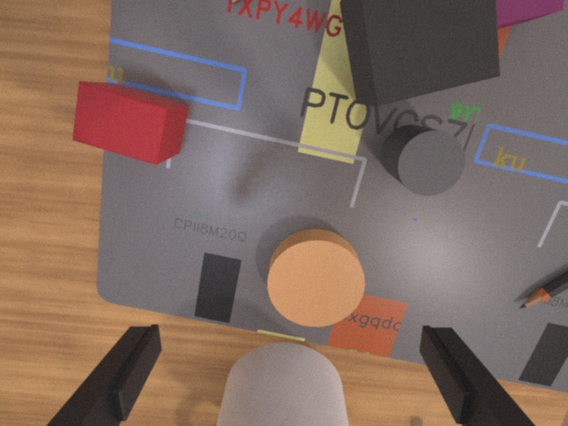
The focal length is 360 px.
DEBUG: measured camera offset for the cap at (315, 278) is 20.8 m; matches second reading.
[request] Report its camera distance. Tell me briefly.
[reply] Roughly 20.8 centimetres. The 20.8 m figure must have the wrong number or unit.
